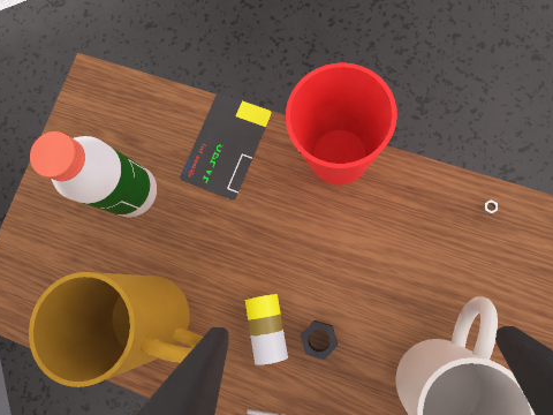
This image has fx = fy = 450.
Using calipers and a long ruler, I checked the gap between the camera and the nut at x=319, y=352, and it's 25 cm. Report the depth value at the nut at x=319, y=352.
The answer is 25 cm.
